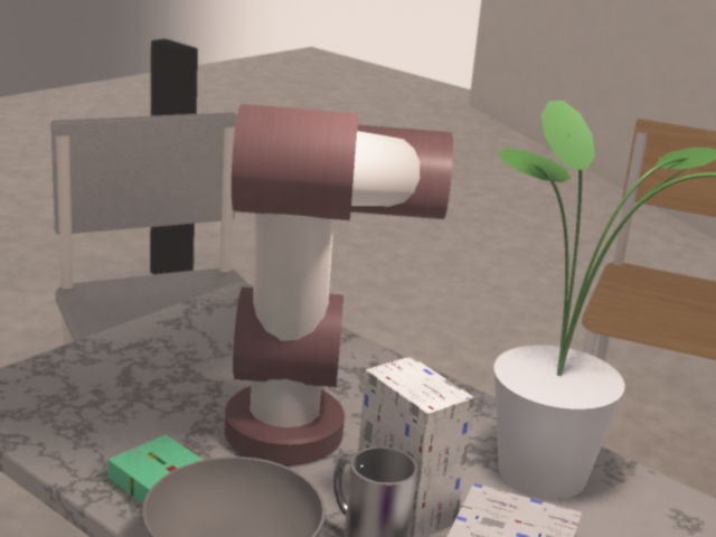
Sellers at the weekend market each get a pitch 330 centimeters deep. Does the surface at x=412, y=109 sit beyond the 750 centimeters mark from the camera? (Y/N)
N
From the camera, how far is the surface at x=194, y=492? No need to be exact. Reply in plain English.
The camera is 118 centimeters from the surface at x=194, y=492.
